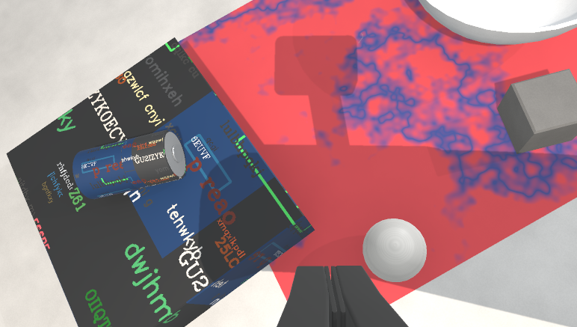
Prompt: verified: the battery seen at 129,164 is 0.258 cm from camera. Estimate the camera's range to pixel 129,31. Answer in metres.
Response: 0.4 m

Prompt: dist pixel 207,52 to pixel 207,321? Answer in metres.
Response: 0.224 m

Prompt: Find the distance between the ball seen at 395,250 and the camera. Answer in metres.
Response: 0.246 m

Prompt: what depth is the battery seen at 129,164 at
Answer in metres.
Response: I think there's been a mix-up: it looks like 0.258 m, not 0.258 cm.

